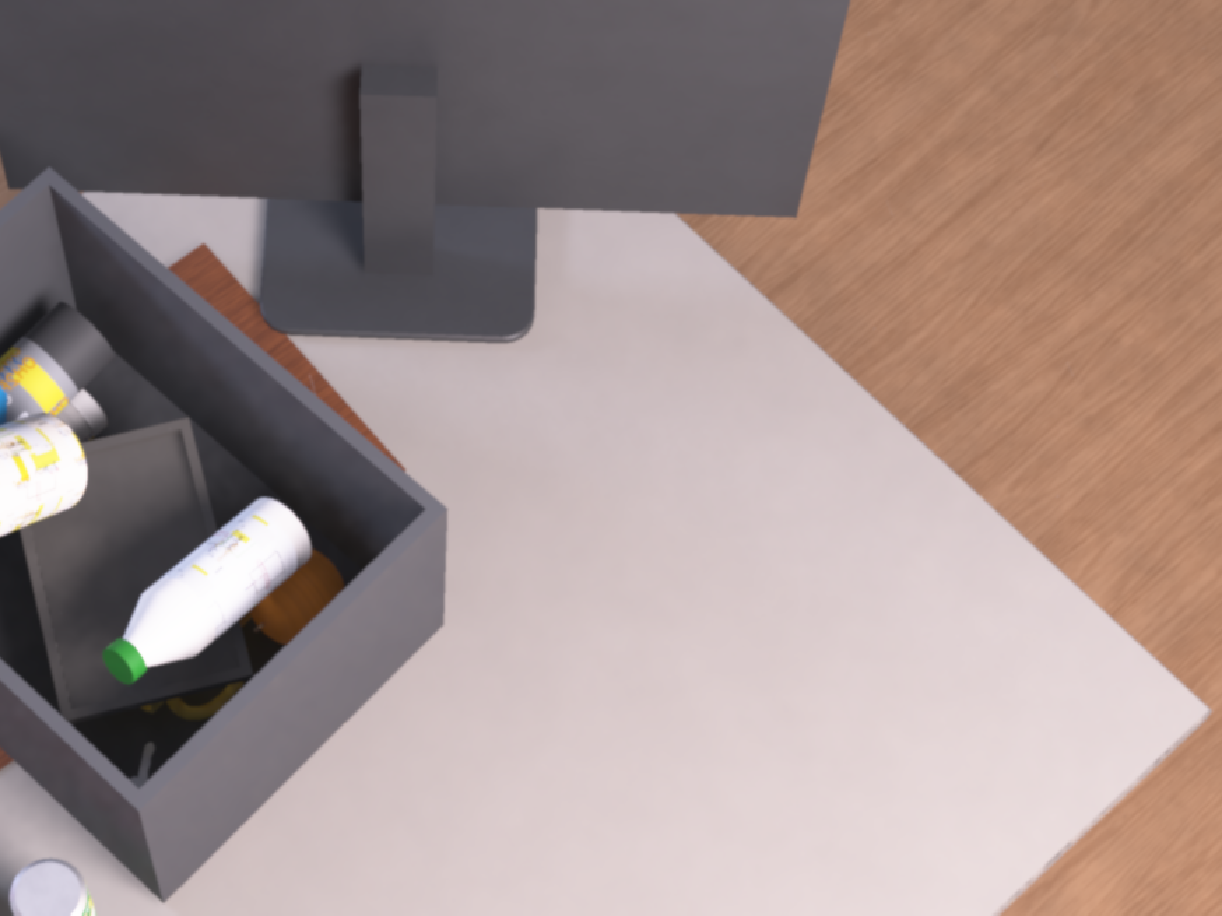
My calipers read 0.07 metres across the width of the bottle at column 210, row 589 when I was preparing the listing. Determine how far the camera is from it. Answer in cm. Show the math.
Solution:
True span ≈ 7.0 cm (your figure)
Edge pixels: (178, 565), (229, 625)
Apparent span = √((229 − 178)² + (625 − 565)²) = 79 px
Focal length ≈ 2890 px
Depth = focal length × true span ÷ apparent span = 2890 × 7.0 ÷ 79 = 256.1 cm
